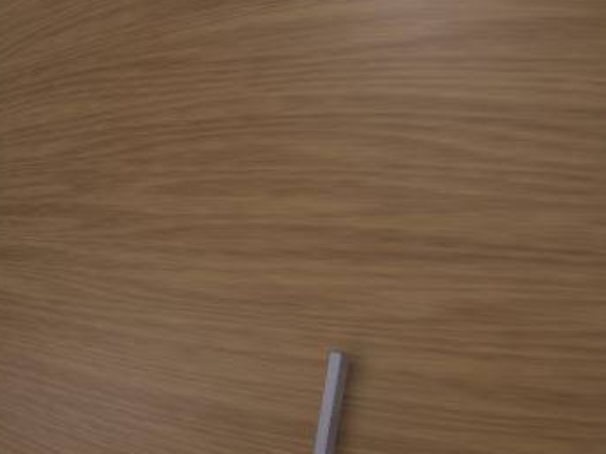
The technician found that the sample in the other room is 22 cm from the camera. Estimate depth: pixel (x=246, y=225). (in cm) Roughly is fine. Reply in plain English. The distance between the lens and pixel (x=246, y=225) is 20 cm.
